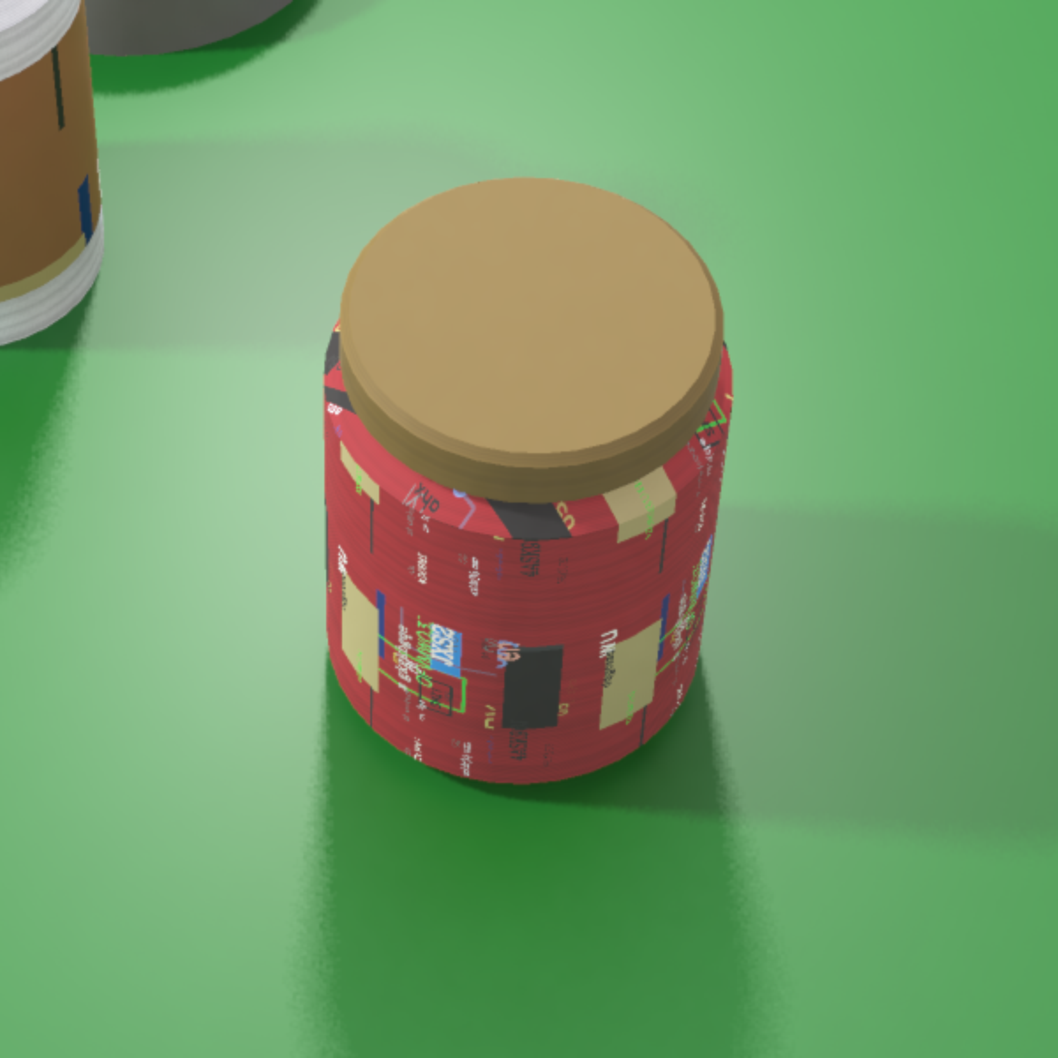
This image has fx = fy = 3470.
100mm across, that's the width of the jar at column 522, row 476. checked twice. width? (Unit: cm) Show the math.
Actual span ≈ 10.0 cm (given)
There's nothing to calculate: the width is 10.0 cm.
